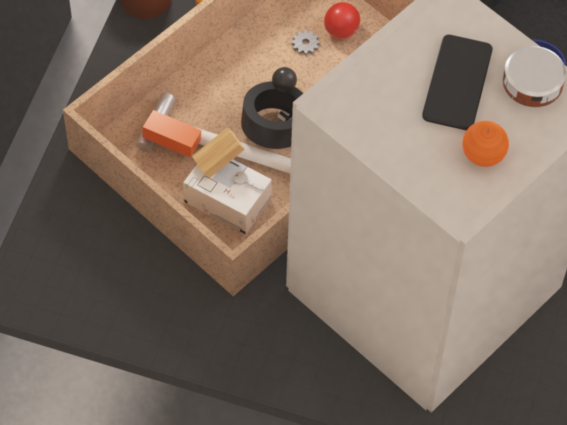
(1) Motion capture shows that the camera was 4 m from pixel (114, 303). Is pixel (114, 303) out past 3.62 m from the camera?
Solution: Yes.
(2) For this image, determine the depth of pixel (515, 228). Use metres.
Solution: 3.46 m.
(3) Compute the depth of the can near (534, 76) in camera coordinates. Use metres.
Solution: 3.4 m.
